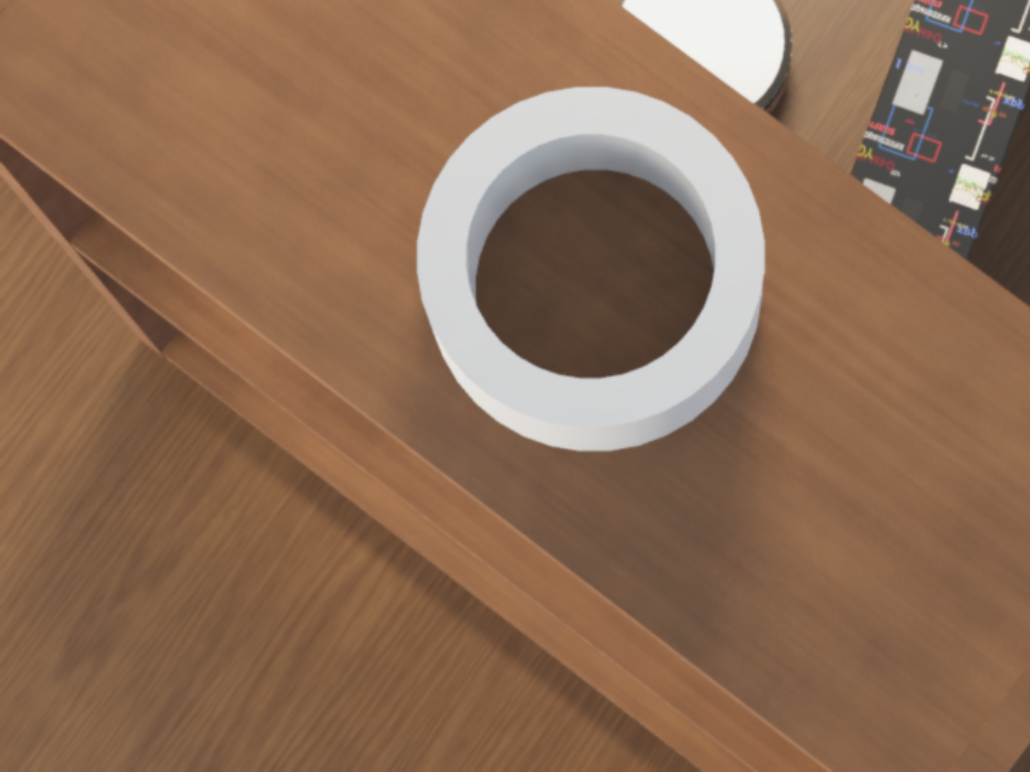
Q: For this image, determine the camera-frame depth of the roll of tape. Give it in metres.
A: 1.099 metres.
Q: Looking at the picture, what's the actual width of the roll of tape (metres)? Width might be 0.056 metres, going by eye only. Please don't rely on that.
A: 0.105 metres.
